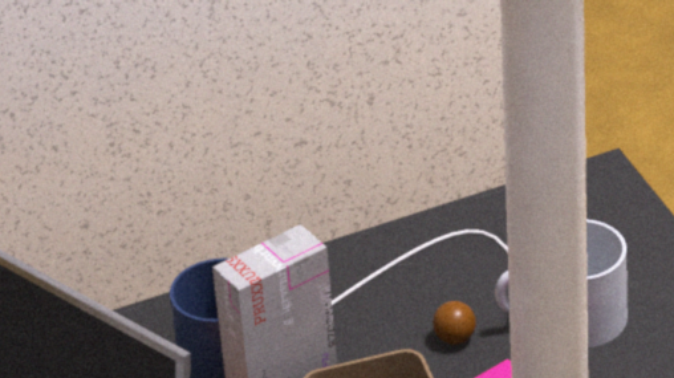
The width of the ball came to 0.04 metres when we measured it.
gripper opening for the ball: 0.04 metres.
